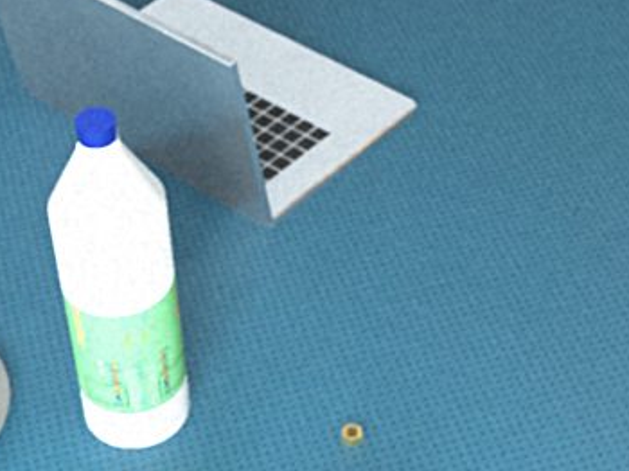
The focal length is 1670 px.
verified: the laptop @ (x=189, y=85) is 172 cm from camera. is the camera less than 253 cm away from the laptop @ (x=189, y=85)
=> yes
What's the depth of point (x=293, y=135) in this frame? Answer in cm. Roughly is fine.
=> 192 cm.
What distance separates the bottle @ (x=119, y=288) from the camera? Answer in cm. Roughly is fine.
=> Depth: 146 cm.
